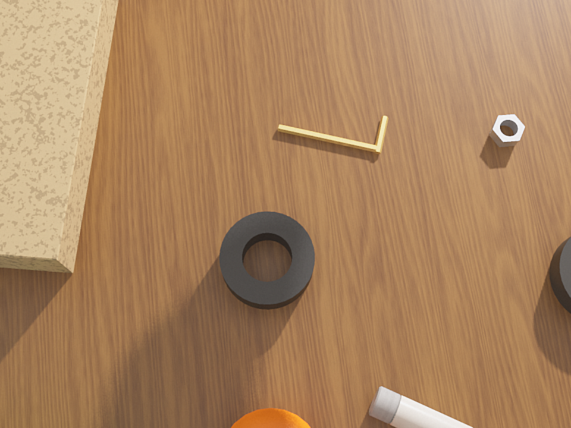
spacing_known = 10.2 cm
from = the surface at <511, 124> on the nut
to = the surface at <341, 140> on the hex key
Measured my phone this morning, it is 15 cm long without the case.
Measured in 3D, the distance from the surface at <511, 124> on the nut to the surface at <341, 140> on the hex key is 10.2 cm.
